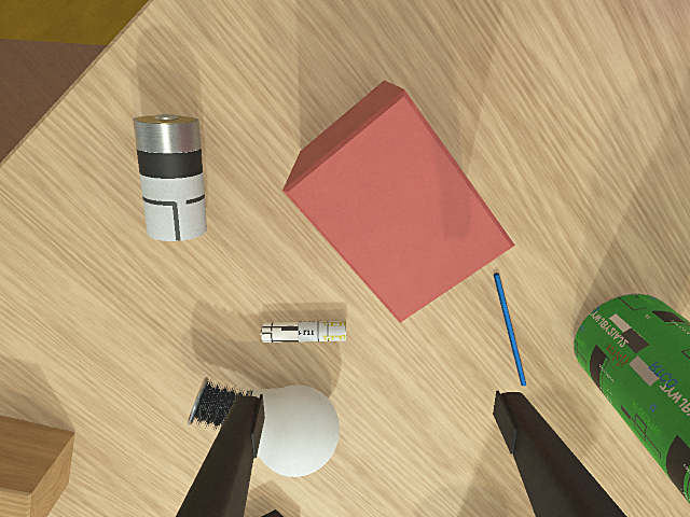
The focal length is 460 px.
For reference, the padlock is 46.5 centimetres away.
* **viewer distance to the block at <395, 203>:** 14.5 centimetres.
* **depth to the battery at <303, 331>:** 23.6 centimetres.
